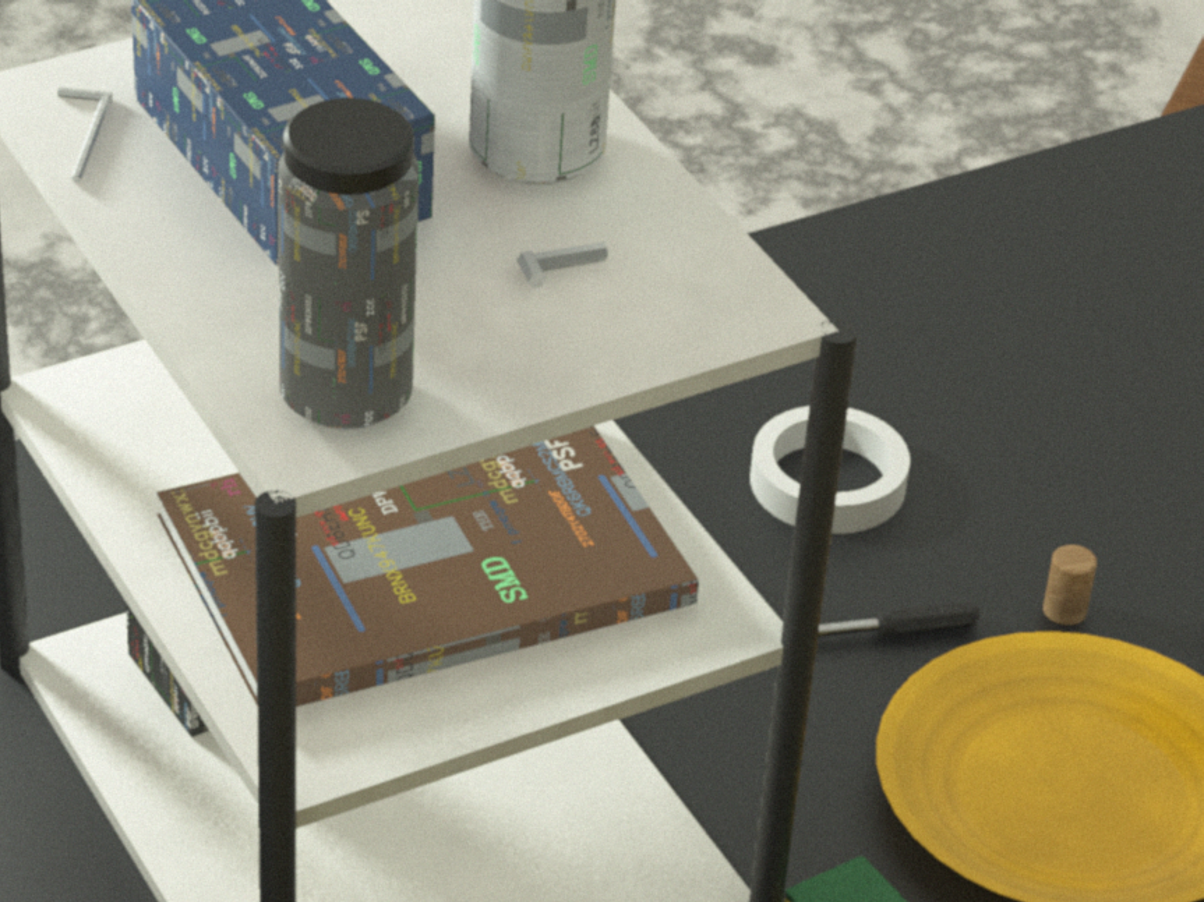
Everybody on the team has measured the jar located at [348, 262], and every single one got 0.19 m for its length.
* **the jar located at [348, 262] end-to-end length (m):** 0.19
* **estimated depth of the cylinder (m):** 2.66
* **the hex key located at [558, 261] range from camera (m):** 2.16
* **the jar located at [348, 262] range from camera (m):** 1.96
